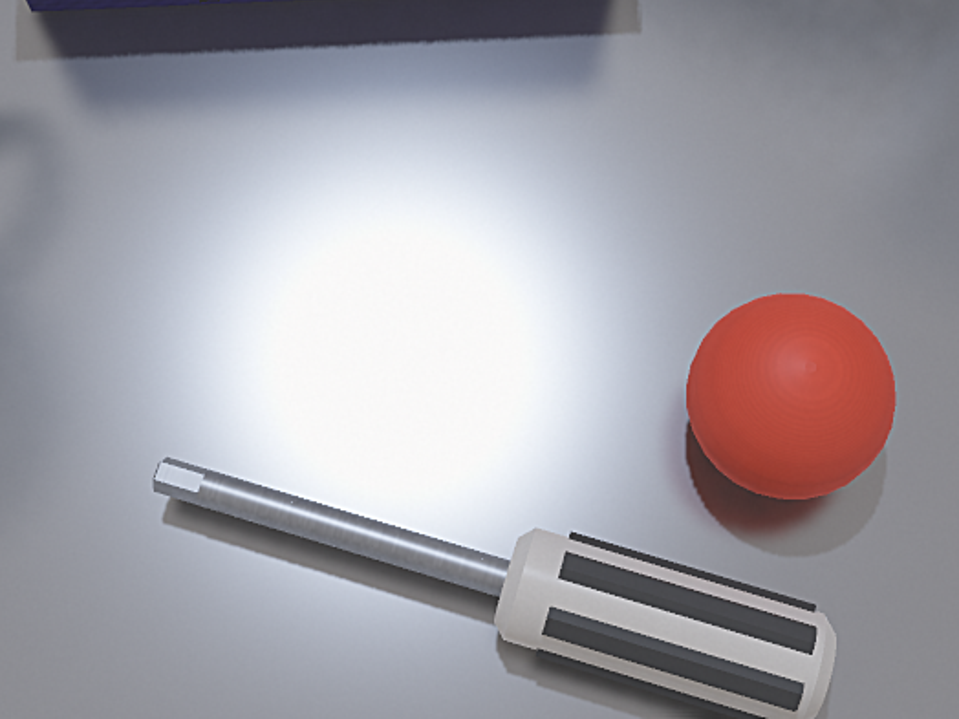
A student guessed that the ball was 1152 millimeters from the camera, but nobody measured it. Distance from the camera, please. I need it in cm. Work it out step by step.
True size ≈ 4.1 cm
Edges: (687, 396), (894, 396)
Size in the image = 894 - 687 = 207 px
Focal length ≈ 1610 px
Depth = focal length * true size / size in the image = 1610 * 4.1 / 207 = 31.9 cm
